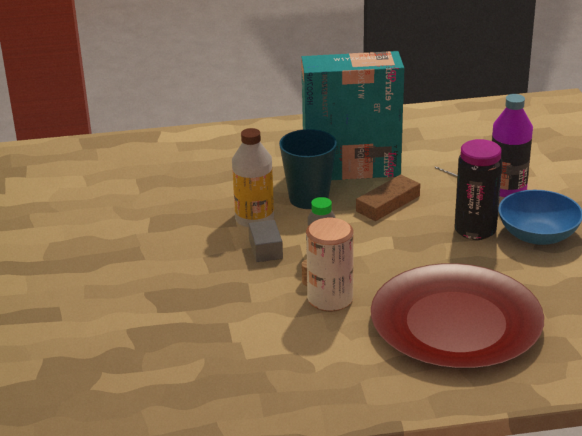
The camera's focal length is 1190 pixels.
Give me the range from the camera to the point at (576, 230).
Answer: Its depth is about 1.86 meters.
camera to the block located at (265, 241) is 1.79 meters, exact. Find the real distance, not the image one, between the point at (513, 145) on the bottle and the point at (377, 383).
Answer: 0.53 meters
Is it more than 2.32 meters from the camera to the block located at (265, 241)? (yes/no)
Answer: no
